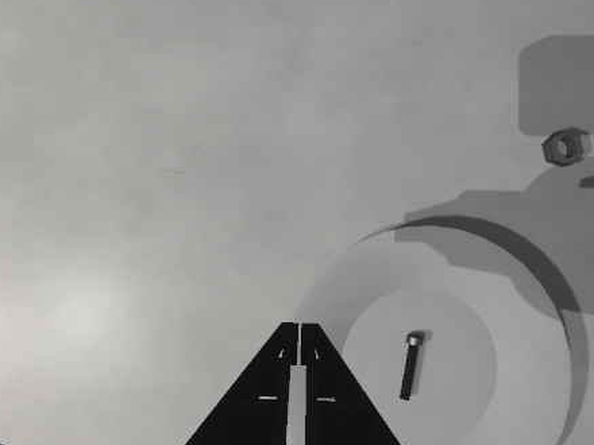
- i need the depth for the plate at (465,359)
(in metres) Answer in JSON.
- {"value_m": 0.282}
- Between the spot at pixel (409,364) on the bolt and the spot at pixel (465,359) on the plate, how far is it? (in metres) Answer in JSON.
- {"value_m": 0.036}
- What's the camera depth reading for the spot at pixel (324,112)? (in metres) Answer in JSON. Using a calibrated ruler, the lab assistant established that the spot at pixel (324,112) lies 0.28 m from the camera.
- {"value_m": 0.28}
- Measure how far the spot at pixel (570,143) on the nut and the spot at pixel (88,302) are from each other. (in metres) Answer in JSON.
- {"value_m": 0.297}
